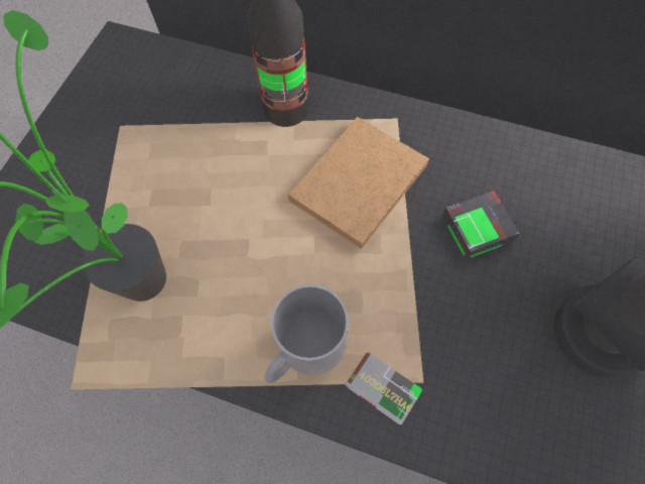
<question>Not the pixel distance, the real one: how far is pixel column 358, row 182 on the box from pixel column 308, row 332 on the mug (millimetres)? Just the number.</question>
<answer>238</answer>
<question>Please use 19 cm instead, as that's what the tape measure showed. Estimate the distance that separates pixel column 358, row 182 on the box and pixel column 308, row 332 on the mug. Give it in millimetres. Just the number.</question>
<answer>190</answer>
